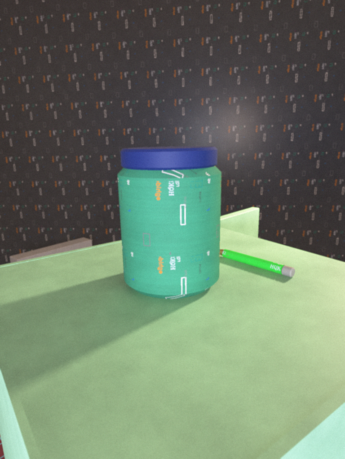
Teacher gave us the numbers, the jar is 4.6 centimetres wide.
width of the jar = 4.6 centimetres
